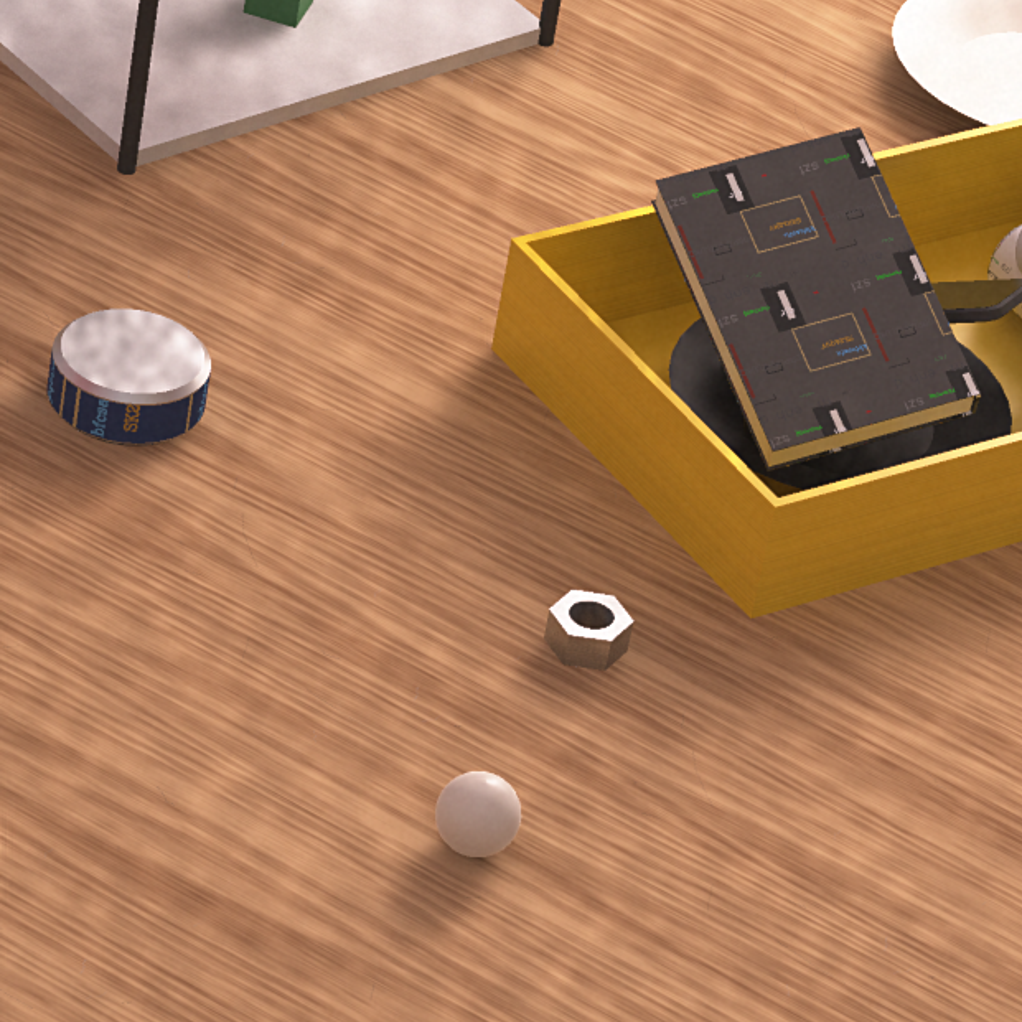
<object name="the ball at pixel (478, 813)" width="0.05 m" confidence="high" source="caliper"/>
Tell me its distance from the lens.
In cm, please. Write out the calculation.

Actual span = 5.0 cm, as given
Endpoints: (435, 814), (520, 814)
Span in the image = 520 - 435 = 85 px
Focal length: about 6080 px
Depth = focal length * actual span / span in the image = 6080 * 5.0 / 85 = 357.6 cm
